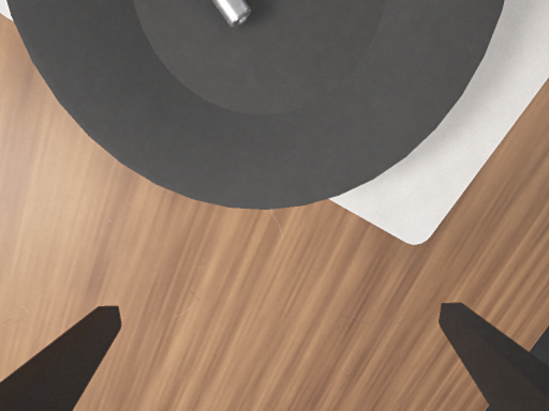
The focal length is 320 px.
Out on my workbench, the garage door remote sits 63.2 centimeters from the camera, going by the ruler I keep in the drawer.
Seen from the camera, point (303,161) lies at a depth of 14.2 centimeters.
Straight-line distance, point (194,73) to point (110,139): 4.5 centimeters.
